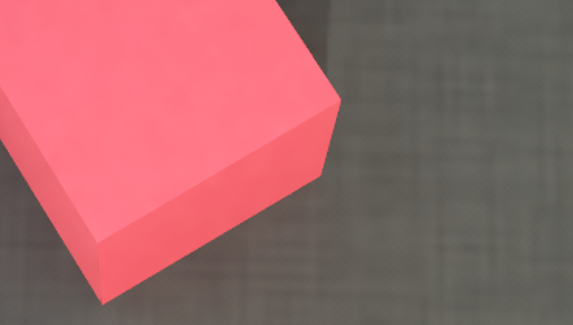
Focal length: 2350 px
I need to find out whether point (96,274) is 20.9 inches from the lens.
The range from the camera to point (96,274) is 16.5 inches.
